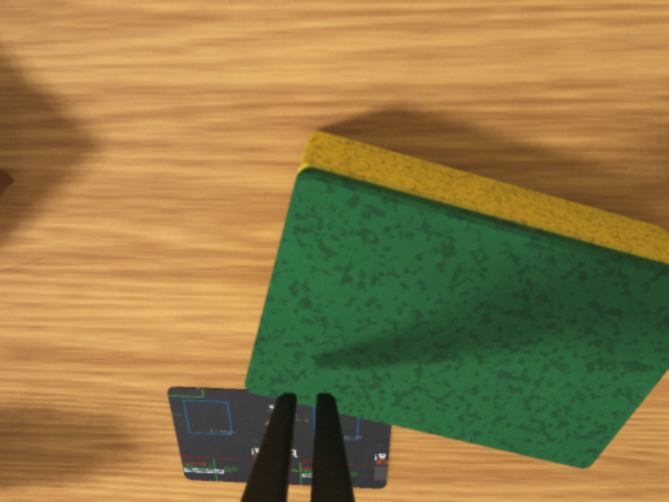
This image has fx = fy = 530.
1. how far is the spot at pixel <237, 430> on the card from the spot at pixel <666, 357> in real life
Around 15.1 cm
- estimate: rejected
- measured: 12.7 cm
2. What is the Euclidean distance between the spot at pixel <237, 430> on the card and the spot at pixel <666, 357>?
12.7 cm
